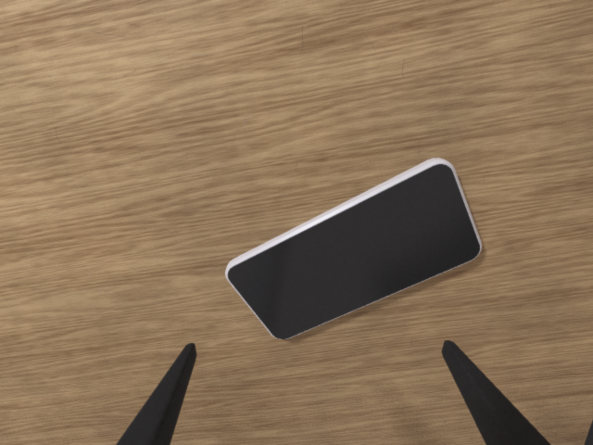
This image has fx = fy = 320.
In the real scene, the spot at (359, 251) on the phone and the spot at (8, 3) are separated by 22.4 centimeters, point to point.
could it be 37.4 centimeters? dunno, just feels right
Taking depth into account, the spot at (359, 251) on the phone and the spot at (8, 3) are 22.4 centimeters apart.
